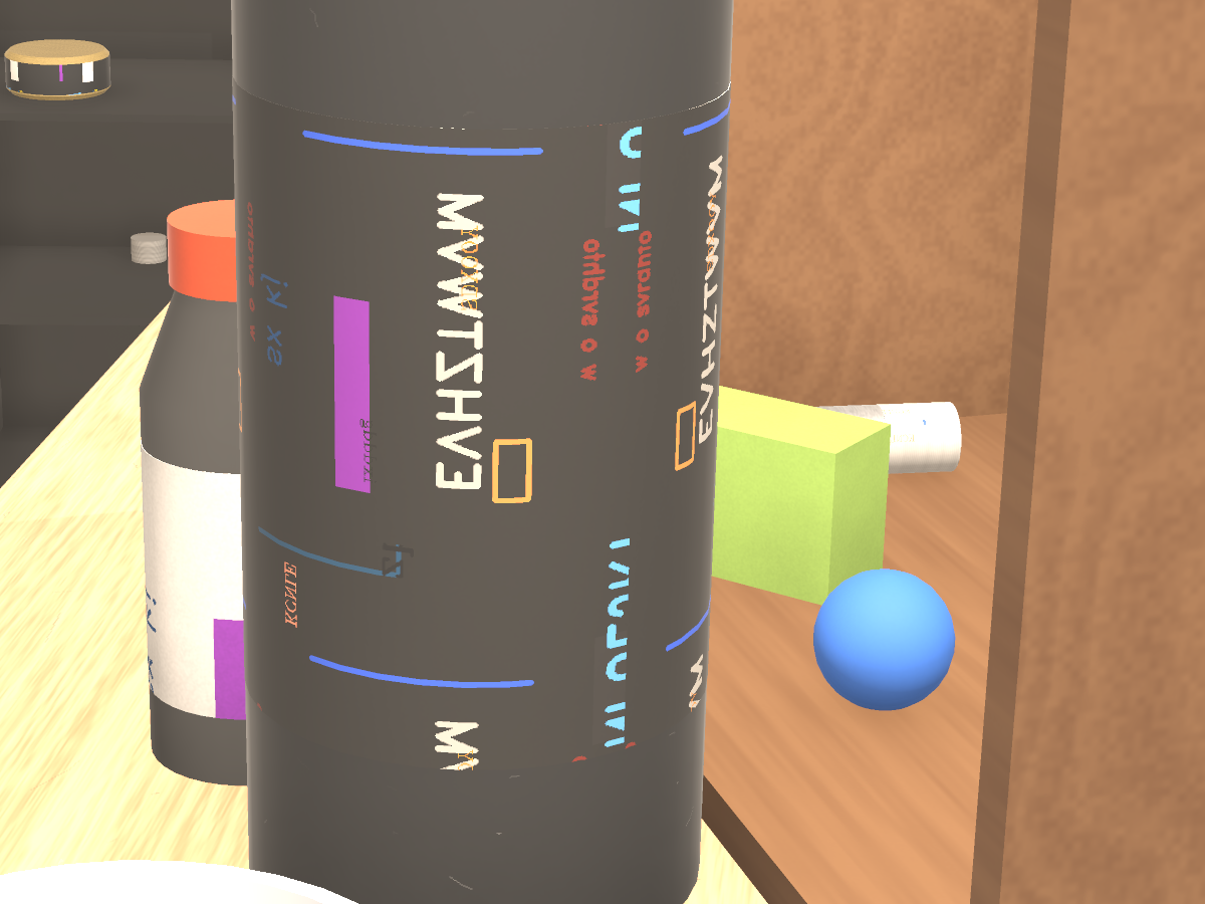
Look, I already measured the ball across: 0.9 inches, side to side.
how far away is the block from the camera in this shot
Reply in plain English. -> The depth at the block is 19.7 inches.
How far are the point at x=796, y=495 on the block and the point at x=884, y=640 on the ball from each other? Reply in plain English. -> Going straight from the point at x=796, y=495 on the block to the point at x=884, y=640 on the ball covers 2.3 inches.
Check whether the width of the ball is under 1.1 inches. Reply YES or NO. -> YES
